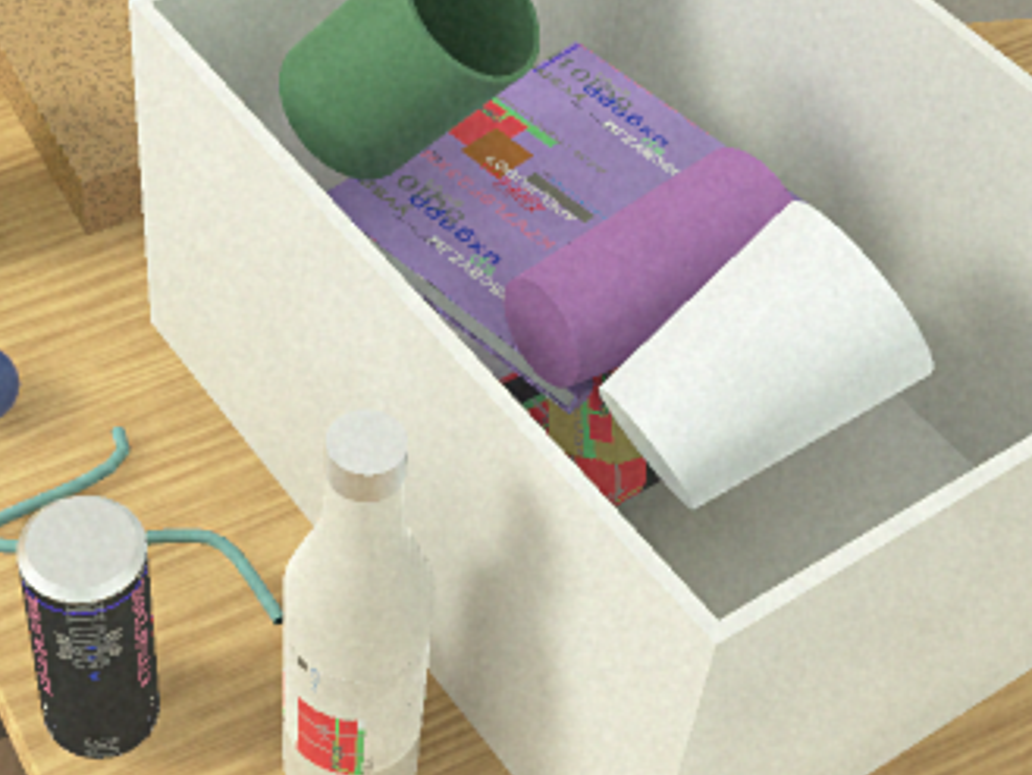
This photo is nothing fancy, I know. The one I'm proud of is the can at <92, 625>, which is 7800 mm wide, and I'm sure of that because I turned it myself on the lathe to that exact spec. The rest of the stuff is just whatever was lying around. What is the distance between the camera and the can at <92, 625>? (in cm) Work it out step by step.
7800 mm can't be right, so I'll go by the picture.
Actual size ≈ 5.0 cm
Edge pixels: (30, 633), (152, 621)
Apparent size = √((152 − 30)² + (633 − 621)²) = 123 px
Focal length ≈ 2100 px
Distance from the camera = focal length × actual size ÷ apparent size = 2100 × 5.0 ÷ 123 = 85.4 cm
